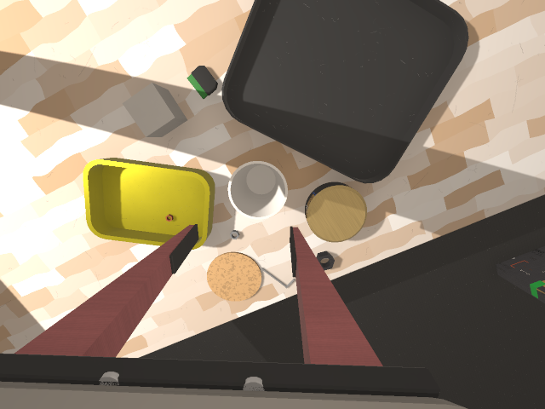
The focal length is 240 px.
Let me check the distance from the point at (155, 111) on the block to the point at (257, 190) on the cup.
16.5 centimeters
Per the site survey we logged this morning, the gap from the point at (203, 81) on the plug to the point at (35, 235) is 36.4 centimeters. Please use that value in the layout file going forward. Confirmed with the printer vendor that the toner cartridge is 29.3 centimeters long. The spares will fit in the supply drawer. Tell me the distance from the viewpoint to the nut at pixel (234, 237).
37.8 centimeters
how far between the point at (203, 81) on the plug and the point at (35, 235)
36.4 centimeters
